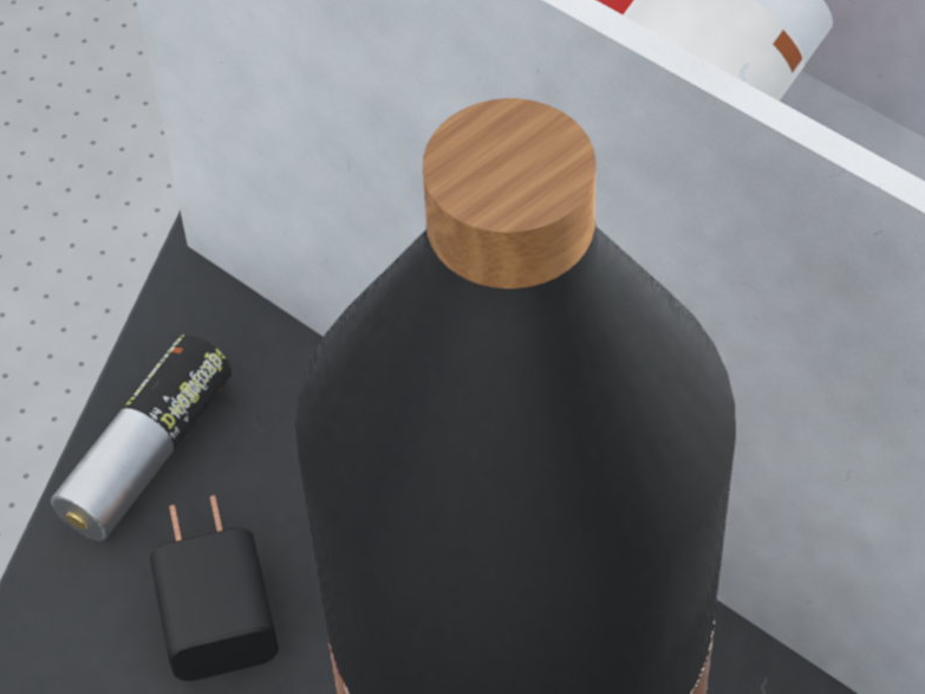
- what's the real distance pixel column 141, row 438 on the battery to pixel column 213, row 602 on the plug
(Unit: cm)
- Approximately 6.5 centimetres.
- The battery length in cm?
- 7.3 centimetres, roughly.
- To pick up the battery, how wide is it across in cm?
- roughly 2.1 centimetres
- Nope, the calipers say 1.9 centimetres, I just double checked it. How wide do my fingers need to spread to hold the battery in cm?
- 1.9 centimetres, as you mentioned.
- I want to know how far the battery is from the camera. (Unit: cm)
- Depth: 64.2 centimetres.
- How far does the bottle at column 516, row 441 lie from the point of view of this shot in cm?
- The camera is 37.2 centimetres from the bottle at column 516, row 441.
